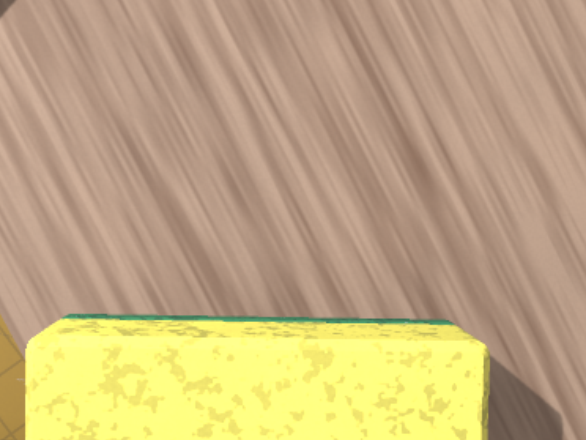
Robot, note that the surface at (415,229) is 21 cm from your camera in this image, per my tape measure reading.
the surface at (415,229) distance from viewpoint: 21 cm
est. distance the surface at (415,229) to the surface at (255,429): 7 cm
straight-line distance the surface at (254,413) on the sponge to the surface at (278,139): 8 cm
